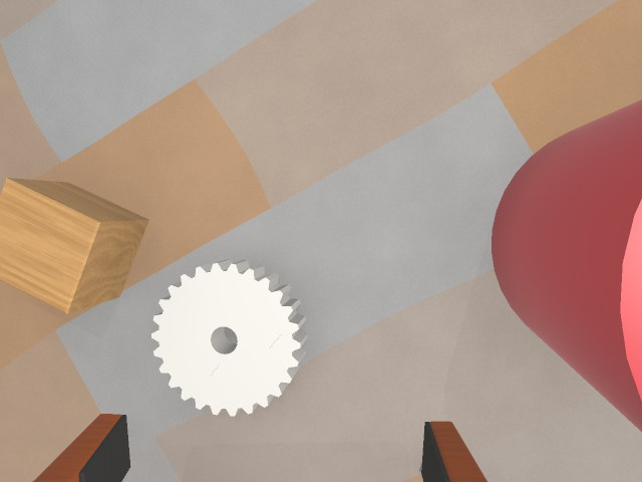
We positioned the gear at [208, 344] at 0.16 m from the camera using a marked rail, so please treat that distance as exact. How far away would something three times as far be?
0.48 m
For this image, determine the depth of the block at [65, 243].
0.146 m
